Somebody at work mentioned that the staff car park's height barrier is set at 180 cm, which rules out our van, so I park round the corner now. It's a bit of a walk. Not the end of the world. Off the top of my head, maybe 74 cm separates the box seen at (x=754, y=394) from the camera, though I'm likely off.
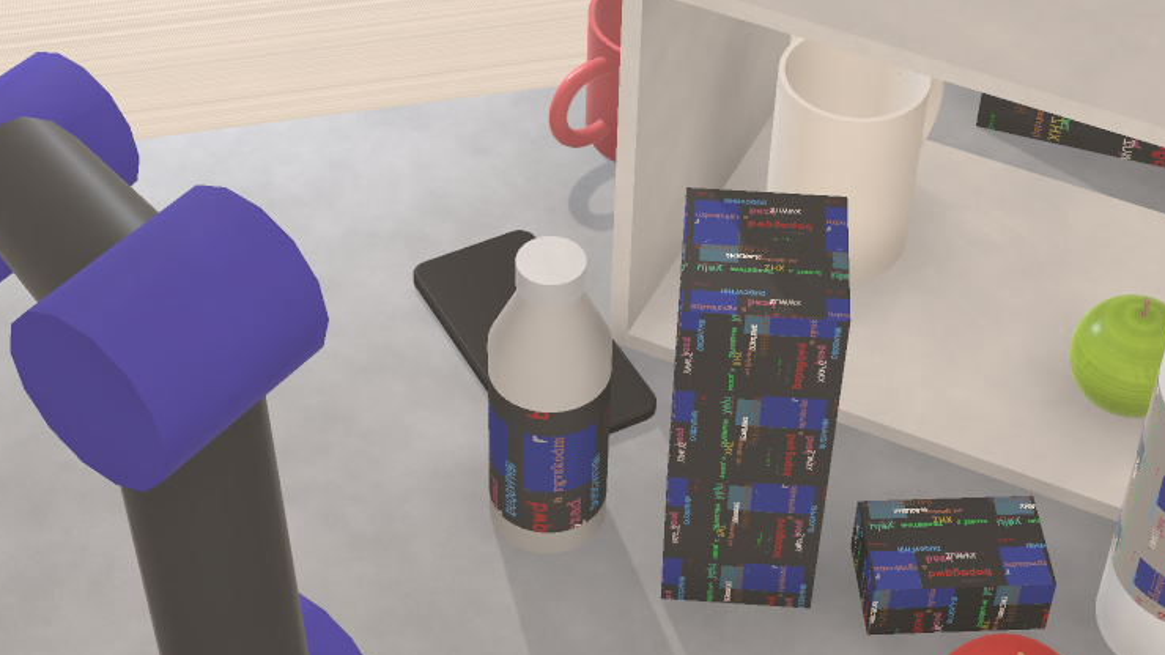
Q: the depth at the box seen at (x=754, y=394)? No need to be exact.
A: Approximately 95 cm.
